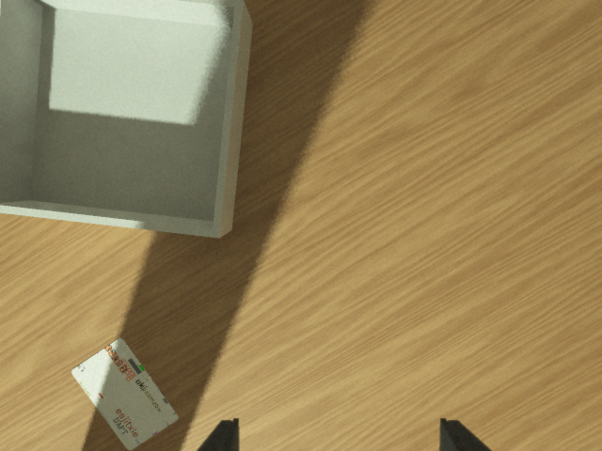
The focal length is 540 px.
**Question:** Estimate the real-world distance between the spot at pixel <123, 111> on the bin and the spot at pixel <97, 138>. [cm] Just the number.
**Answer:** 3.1

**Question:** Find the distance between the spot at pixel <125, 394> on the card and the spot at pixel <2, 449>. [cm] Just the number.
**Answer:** 12.1

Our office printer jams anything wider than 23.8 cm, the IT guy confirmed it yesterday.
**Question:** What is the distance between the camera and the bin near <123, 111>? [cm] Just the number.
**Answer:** 43.7

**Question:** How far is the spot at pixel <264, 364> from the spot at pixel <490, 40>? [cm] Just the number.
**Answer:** 32.2

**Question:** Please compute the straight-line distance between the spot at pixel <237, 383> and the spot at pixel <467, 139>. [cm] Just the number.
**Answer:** 28

